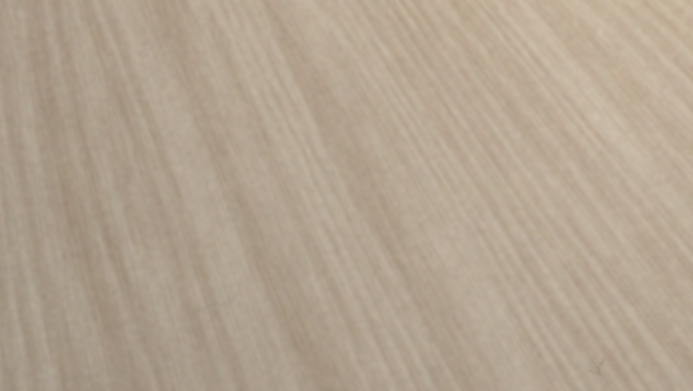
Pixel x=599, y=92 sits 26.4 cm from the camera.
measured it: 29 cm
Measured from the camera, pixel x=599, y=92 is 29 cm away.
